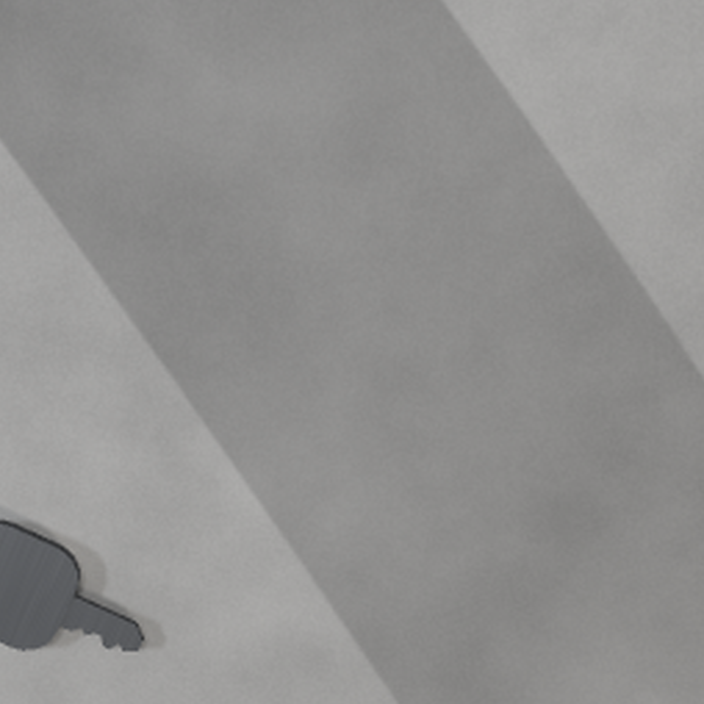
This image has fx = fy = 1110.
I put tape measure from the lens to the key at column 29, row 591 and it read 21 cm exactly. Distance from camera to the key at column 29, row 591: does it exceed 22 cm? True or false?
false
